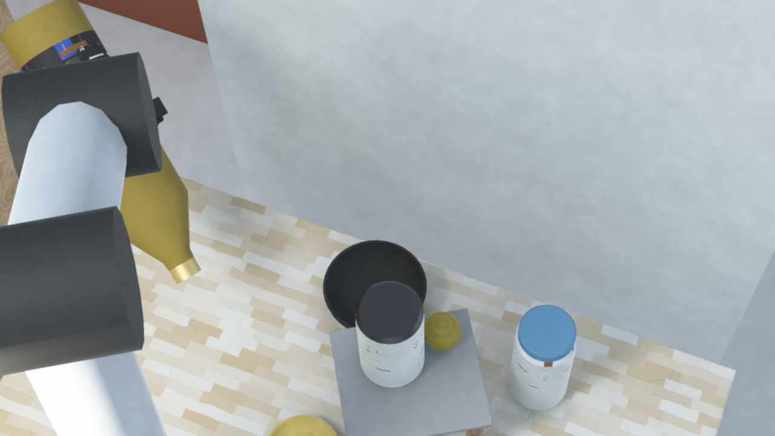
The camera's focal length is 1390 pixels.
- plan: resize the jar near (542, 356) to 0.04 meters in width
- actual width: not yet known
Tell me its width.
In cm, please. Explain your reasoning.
Distance ~ 141.1 cm
Endpoints: (513, 353), (572, 361)
Size in pixels = sqrt((572 - 513)**2 + (361 - 353)**2) = 60 px
Actual size = distance * size in pixels / focal length = 141.1 * 60 / 1390 = 6.1 cm
